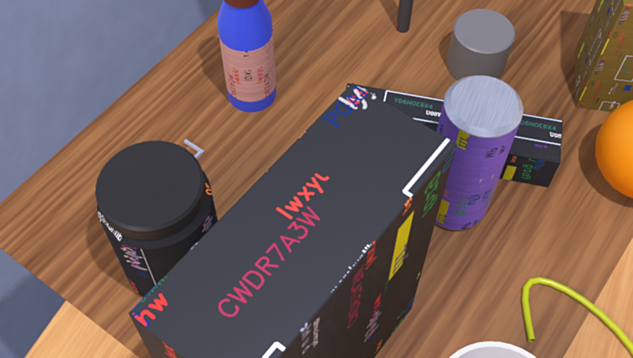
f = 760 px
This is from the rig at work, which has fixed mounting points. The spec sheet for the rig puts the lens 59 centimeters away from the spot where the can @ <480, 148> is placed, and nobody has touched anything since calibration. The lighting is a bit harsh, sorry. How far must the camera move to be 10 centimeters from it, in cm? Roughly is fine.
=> 49 centimeters
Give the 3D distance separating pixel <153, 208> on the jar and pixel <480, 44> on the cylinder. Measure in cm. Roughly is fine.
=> 38 centimeters
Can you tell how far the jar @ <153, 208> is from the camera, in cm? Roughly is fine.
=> 56 centimeters
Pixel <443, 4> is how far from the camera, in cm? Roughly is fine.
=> 86 centimeters
